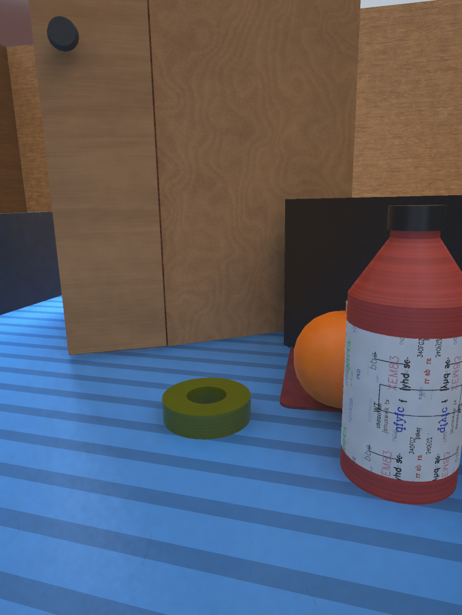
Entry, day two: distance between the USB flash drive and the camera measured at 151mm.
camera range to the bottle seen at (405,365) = 230mm
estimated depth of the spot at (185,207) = 491mm
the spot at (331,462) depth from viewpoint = 289mm
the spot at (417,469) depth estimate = 242mm
